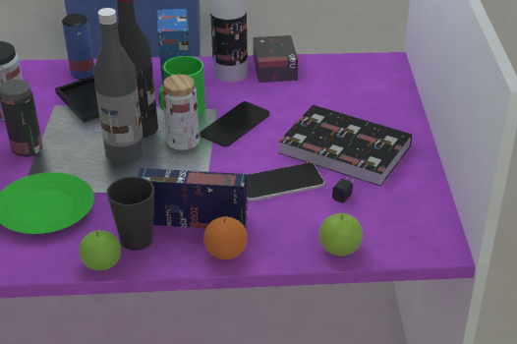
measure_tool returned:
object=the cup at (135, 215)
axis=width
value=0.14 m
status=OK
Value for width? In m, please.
0.14 m
